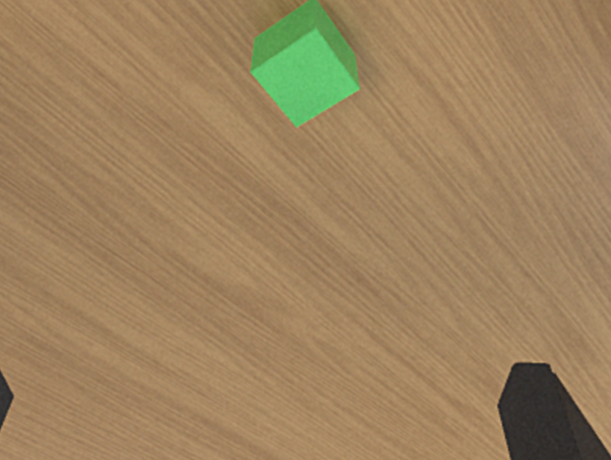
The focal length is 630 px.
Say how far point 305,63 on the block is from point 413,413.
0.282 metres.
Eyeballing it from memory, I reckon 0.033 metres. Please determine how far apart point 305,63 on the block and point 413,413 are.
0.282 metres.
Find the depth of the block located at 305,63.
0.223 metres.
